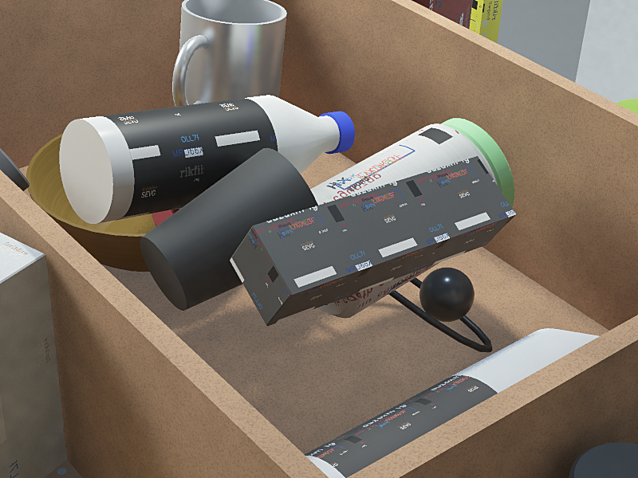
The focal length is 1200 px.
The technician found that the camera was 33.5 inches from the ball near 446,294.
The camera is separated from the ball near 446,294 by 33.5 inches.
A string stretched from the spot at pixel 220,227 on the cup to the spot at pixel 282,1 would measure 16.5 inches.
